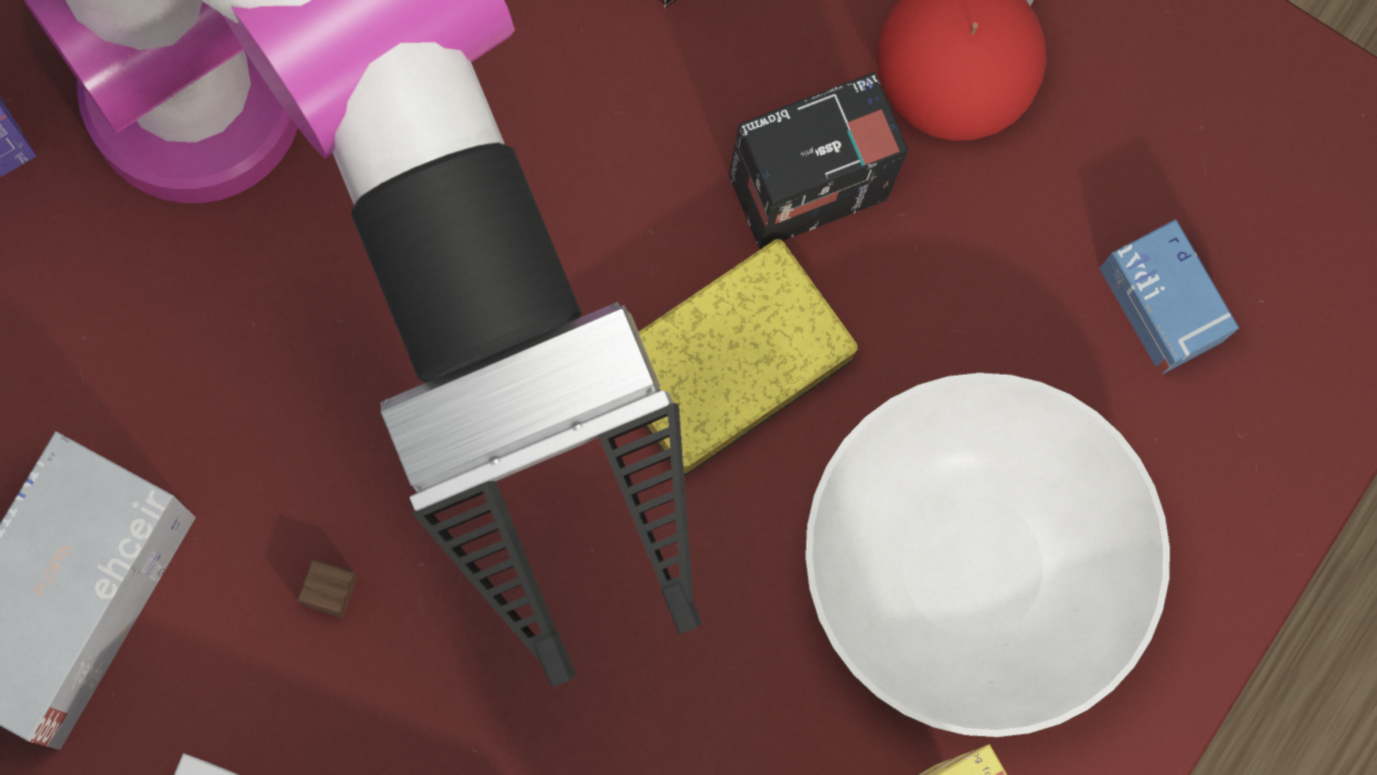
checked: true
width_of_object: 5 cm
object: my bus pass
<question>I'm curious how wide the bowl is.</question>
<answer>approx. 17 cm</answer>
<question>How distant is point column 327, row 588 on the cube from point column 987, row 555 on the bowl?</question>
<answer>approx. 32 cm</answer>
